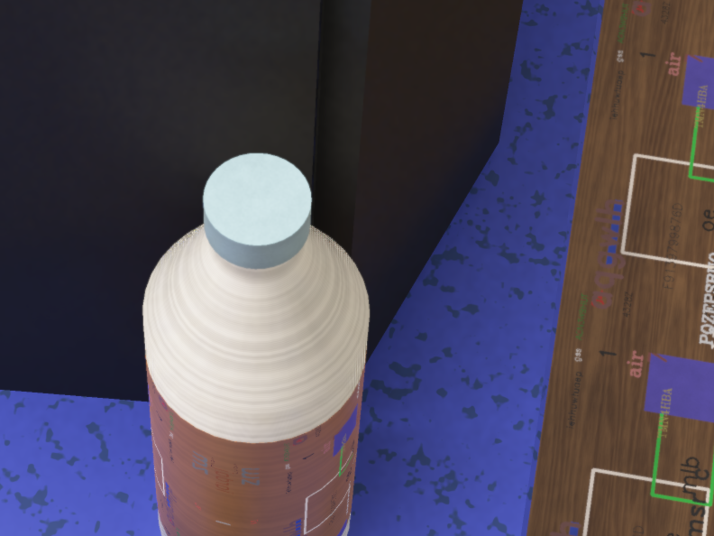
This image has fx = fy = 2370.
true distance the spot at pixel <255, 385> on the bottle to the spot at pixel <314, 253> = 4.3 centimetres
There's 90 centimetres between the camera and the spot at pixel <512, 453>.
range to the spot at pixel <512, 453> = 90 centimetres
